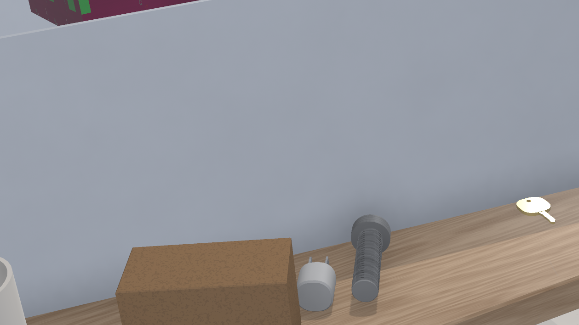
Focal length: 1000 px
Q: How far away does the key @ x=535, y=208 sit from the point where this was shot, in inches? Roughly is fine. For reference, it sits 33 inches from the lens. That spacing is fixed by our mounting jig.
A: 33 inches
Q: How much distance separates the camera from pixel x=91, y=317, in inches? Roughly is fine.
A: approximately 30 inches
